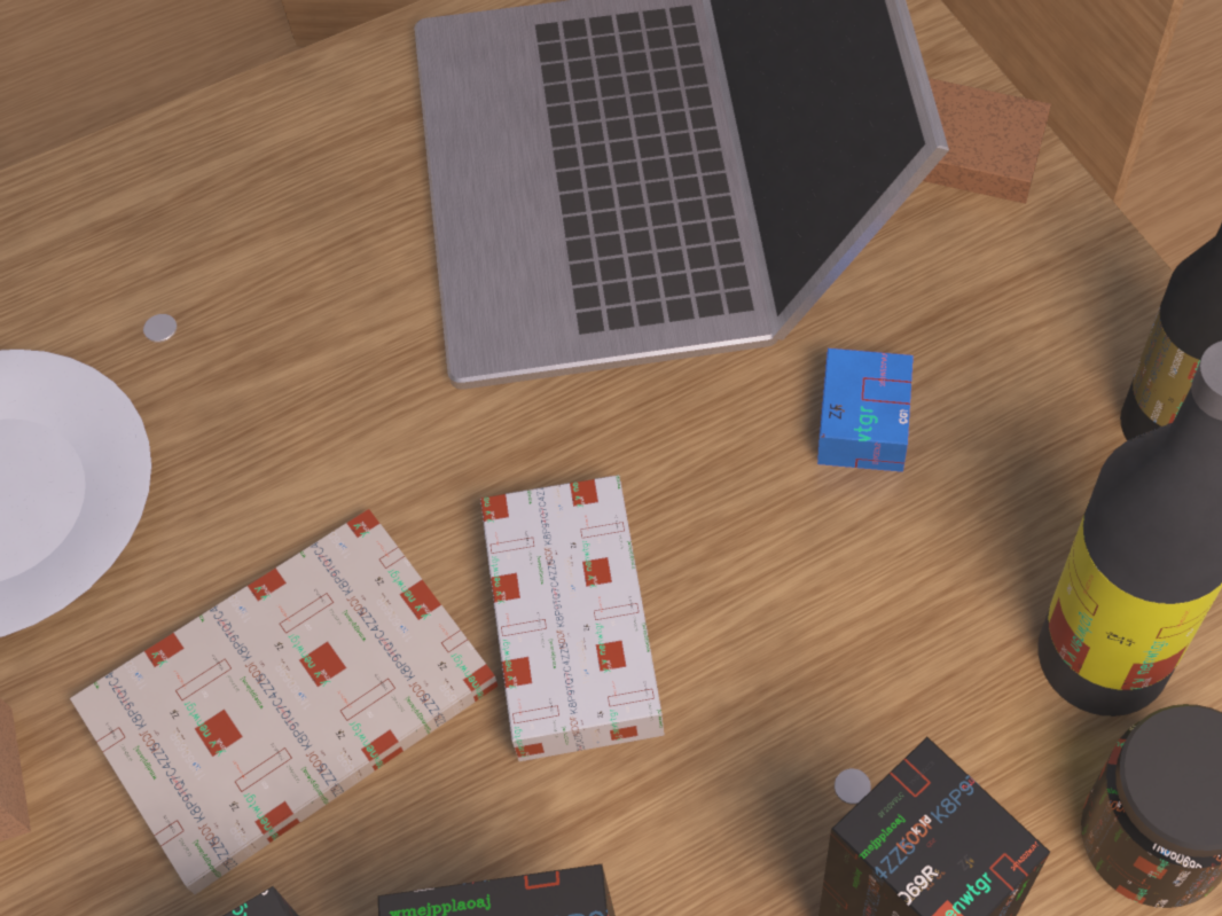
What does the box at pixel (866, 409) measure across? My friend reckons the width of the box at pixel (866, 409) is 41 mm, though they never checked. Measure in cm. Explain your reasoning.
Depth ≈ 101.7 cm
Opposite edges: (822, 406), (909, 413)
Size in pixels = sqrt((909 - 822)^2 + (413 - 406)^2) = 87 px
Focal length ≈ 1710 px
True size = depth * size in pixels / focal length = 101.7 * 87 / 1710 = 5.2 cm
